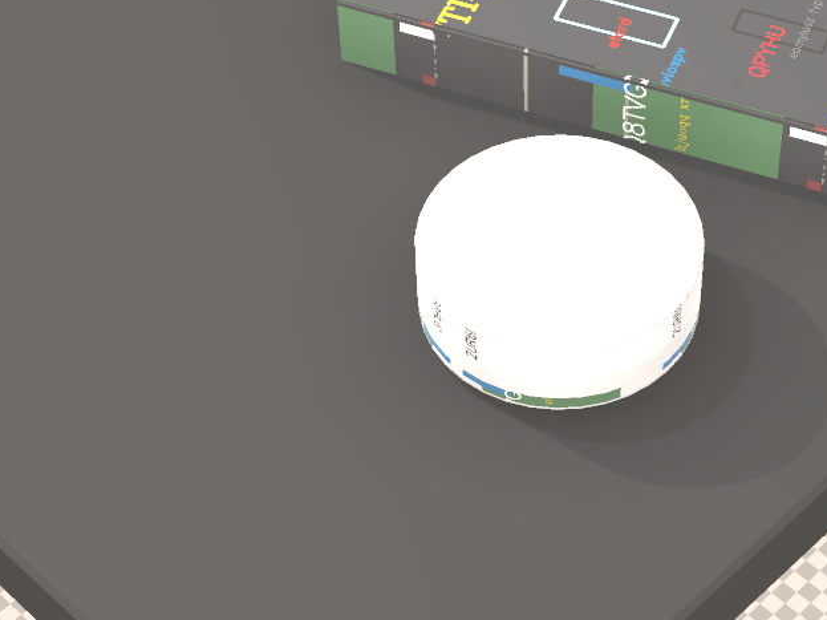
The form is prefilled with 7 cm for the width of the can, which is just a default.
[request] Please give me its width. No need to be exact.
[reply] 8 cm.
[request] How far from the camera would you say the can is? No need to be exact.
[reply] 70 cm.
